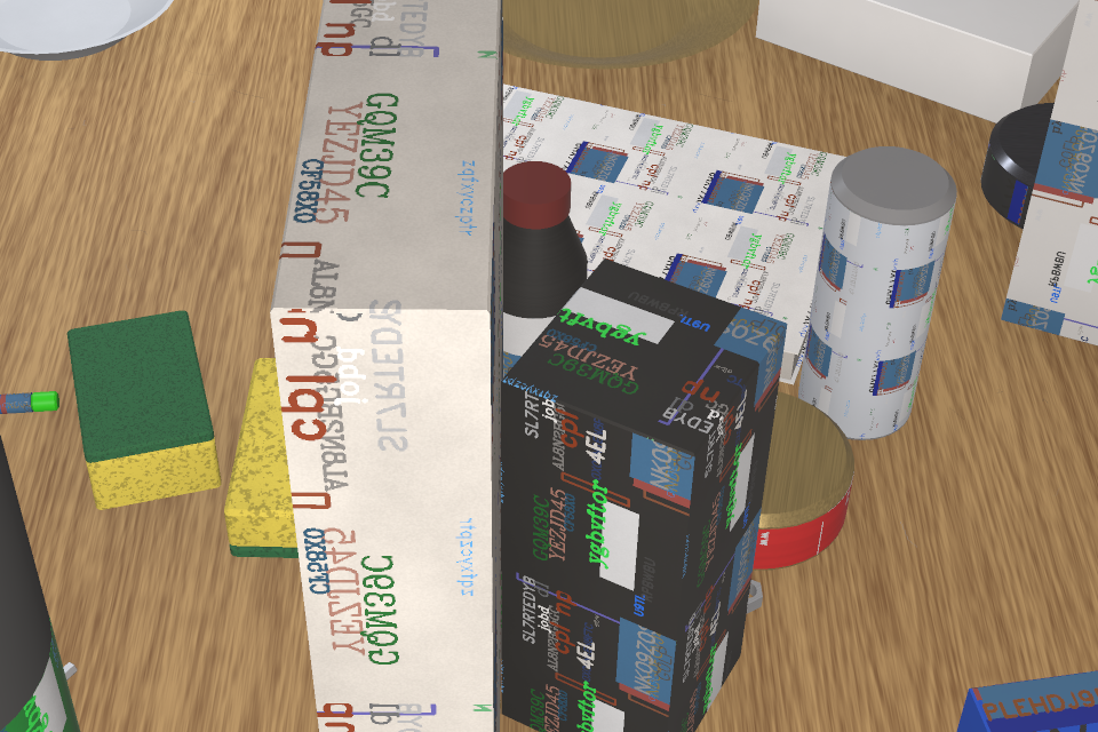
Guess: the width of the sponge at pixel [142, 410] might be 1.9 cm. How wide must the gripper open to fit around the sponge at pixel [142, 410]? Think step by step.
Depth ≈ 78.6 cm
Endpoints: (79, 420), (205, 397)
Apparent span = √((205 - 79)² + (420 - 397)²) = 128 px
Focal length ≈ 1790 px
True span = depth × apparent span / focal length = 78.6 × 128 / 1790 = 5.6 cm
